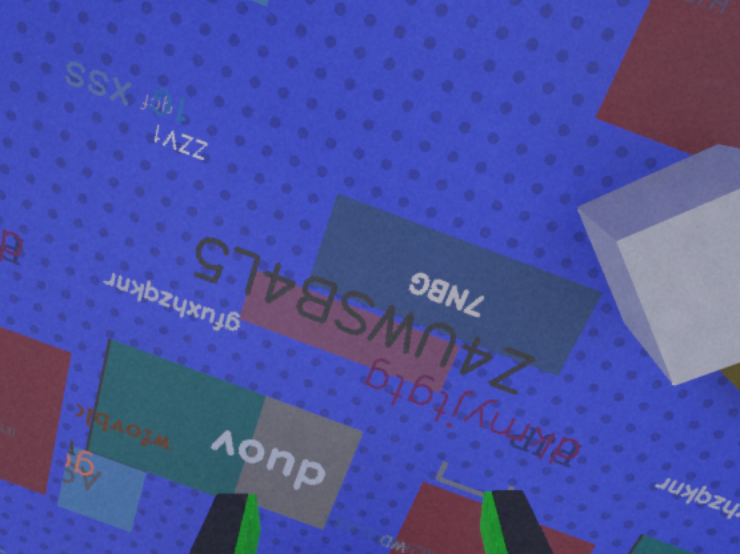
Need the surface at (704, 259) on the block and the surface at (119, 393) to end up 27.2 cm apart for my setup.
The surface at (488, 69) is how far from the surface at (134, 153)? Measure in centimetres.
approx 12.3 cm

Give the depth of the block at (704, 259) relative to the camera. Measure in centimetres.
14.7 cm.

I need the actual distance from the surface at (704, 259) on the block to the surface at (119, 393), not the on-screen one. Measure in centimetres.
approx 21.2 cm

